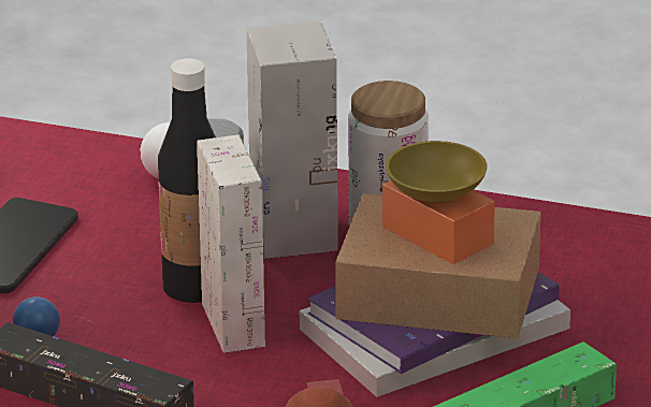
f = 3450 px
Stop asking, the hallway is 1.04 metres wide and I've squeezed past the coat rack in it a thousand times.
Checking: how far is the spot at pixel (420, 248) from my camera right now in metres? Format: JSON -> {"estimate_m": 3.07}
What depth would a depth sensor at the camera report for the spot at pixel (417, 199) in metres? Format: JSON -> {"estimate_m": 3.05}
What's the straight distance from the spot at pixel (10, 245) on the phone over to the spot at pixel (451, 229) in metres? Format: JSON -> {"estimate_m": 0.47}
